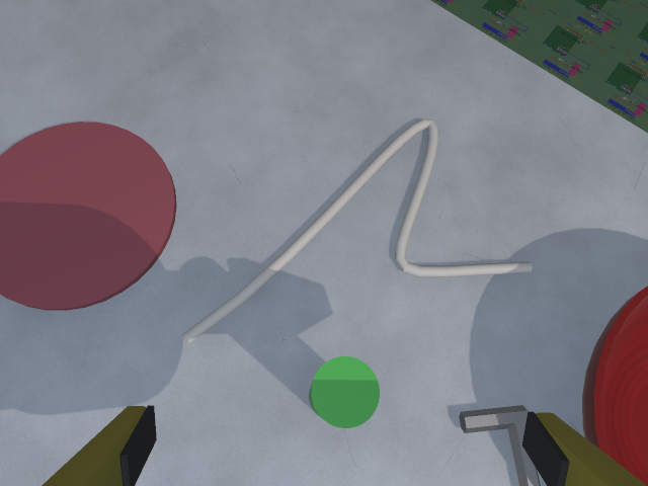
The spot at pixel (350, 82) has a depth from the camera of 27.3 centimeters.
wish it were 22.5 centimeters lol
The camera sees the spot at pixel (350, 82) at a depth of 27.3 centimeters.
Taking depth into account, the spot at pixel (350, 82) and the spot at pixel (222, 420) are 19.5 centimeters apart.
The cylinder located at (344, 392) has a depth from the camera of 13.8 centimeters.
